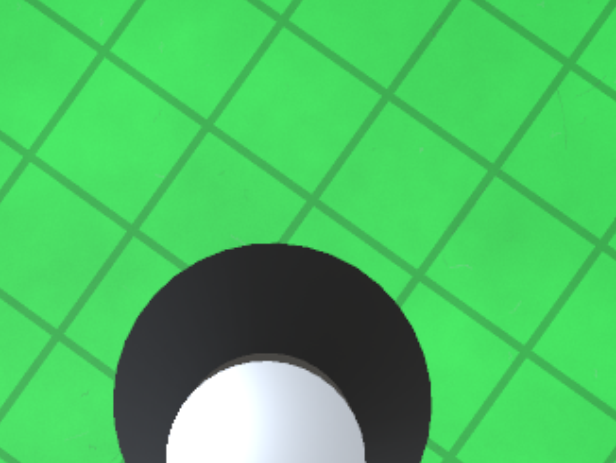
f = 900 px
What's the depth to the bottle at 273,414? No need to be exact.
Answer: about 0.13 m
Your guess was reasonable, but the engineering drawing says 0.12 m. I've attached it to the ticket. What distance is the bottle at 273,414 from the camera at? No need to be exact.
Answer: 0.12 m
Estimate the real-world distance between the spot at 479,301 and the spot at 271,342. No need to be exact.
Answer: about 0.17 m
